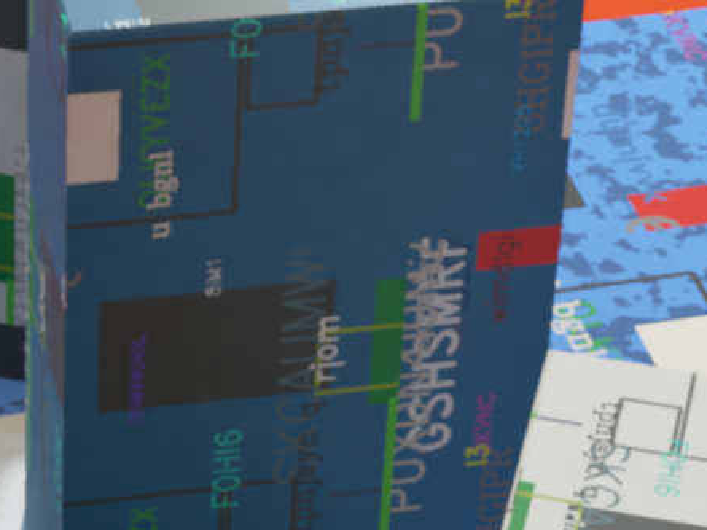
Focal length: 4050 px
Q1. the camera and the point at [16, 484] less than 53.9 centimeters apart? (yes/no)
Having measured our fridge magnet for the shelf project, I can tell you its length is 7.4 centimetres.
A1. No.

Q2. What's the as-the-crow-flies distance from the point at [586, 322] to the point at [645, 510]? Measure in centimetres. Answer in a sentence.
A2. The point at [586, 322] and the point at [645, 510] are 32.3 centimeters apart.

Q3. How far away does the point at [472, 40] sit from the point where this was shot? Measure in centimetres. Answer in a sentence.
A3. The z-distance from the camera to the point at [472, 40] is 66.6 centimeters.

